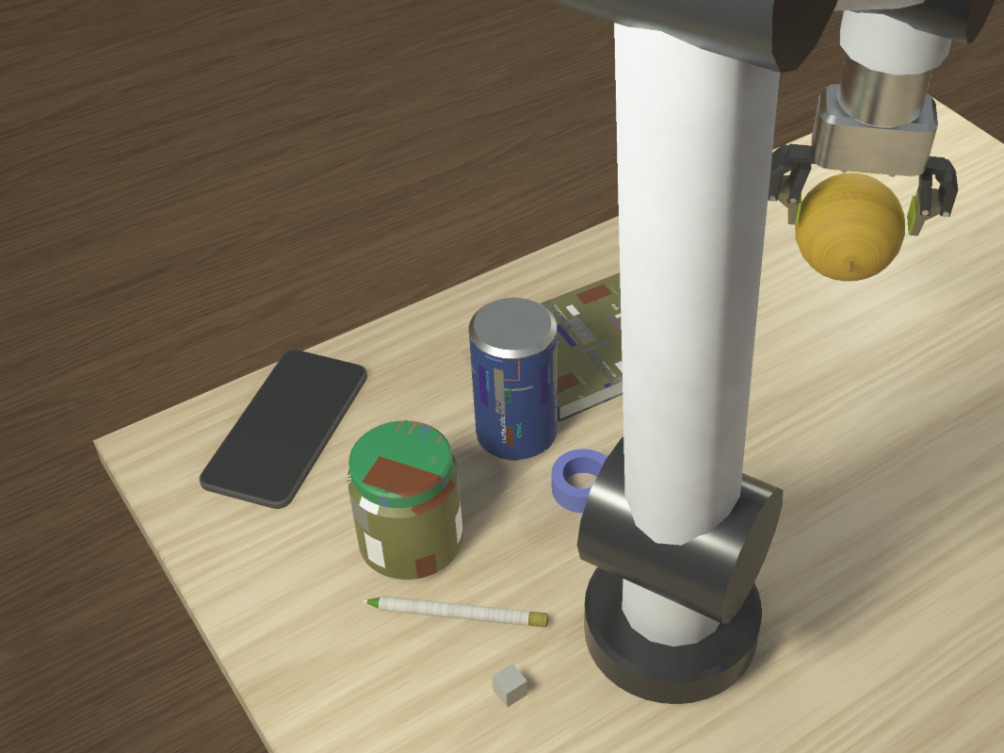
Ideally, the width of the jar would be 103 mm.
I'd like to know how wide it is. 75 mm
